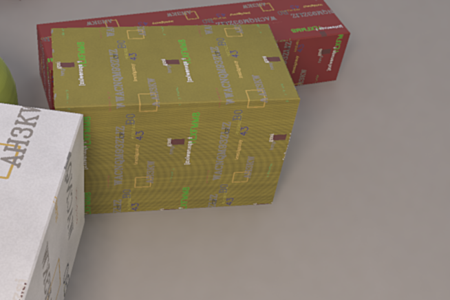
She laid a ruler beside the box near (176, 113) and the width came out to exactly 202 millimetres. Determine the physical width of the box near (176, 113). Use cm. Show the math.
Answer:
Actual size = 20.2 cm (given)
Answer: 20.2 cm
